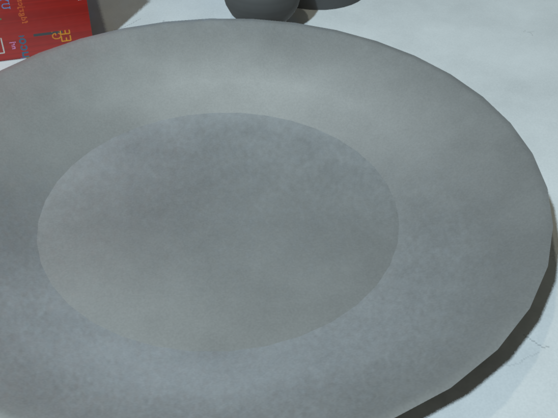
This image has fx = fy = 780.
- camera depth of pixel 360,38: 0.349m
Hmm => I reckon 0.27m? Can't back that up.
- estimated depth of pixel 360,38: 0.349m
